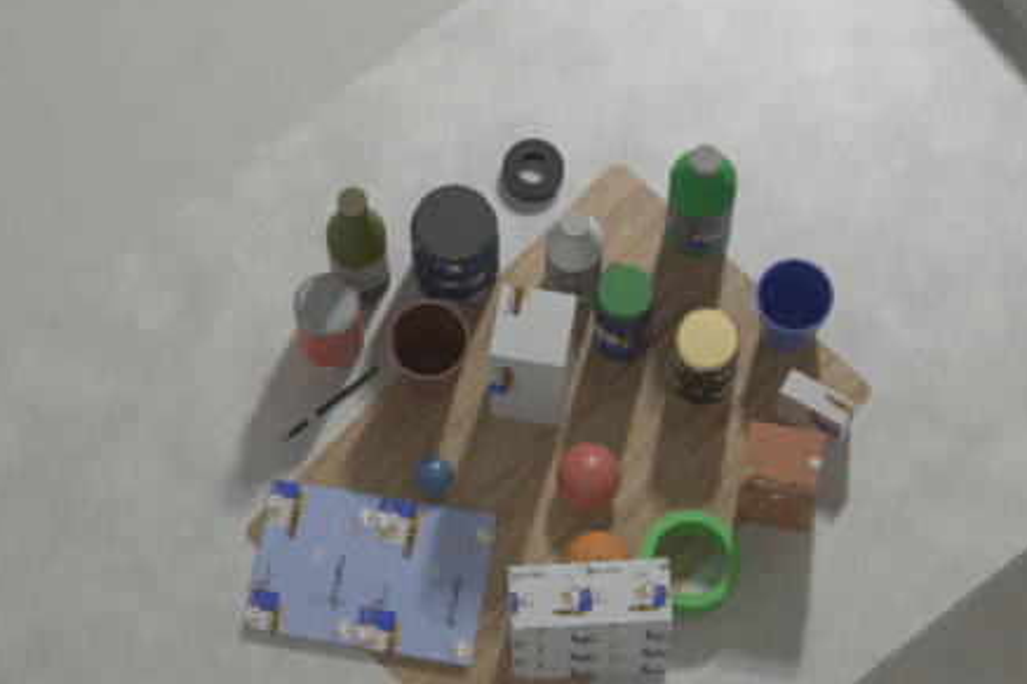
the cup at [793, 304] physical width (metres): 0.08
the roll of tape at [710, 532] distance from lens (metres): 4.28
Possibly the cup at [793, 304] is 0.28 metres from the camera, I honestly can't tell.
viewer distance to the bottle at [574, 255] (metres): 4.26
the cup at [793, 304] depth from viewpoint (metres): 4.38
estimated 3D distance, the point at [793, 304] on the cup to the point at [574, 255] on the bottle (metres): 0.26
